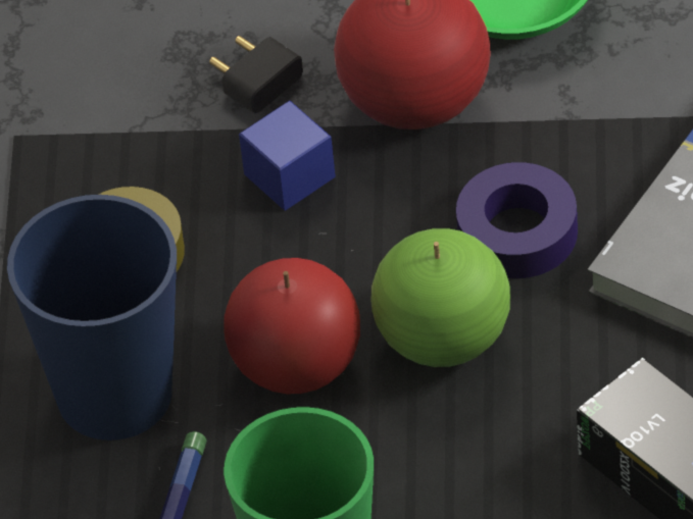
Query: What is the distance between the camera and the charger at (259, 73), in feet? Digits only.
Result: 8.3
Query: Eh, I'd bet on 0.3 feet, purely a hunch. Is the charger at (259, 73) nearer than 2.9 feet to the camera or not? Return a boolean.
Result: false
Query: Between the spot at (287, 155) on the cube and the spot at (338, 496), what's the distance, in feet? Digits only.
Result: 0.8
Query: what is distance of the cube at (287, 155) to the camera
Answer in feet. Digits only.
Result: 8.1
